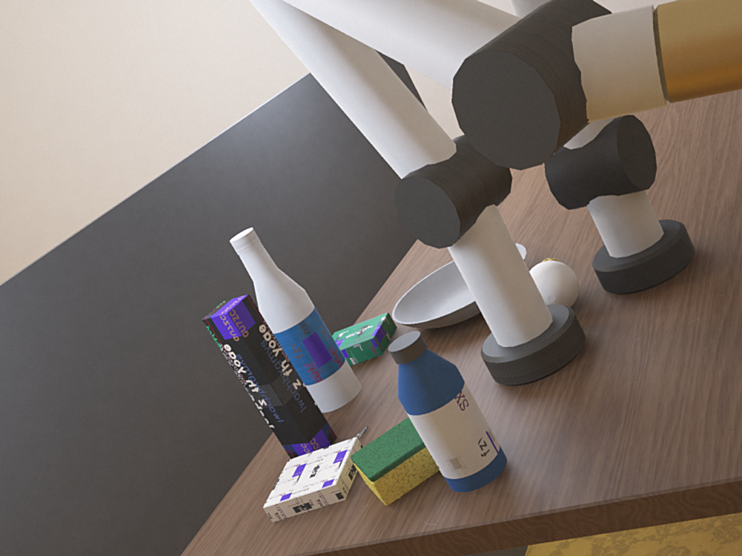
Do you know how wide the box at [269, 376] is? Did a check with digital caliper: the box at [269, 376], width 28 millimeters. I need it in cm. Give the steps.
Actual size ≈ 2.8 cm, as given
No estimate is needed, so the answer is 2.8 cm.
